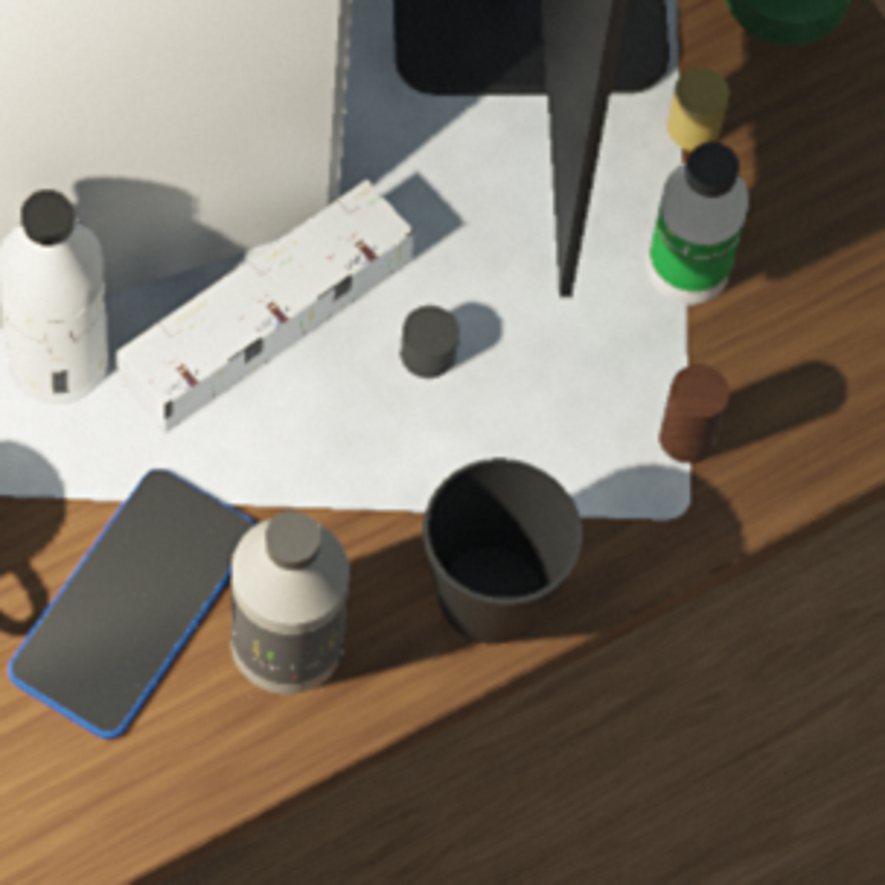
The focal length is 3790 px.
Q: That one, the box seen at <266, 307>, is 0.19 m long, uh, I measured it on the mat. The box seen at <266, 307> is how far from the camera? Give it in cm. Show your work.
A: Actual size ≈ 19.0 cm (from the question)
Edges: (135, 397), (397, 213)
Size in pixels = √((397 - 135)² + (397 - 213)²) = 320 px
Distance = focal length · actual size / size in pixels = 3790 · 19.0 / 320 = 225.0 cm
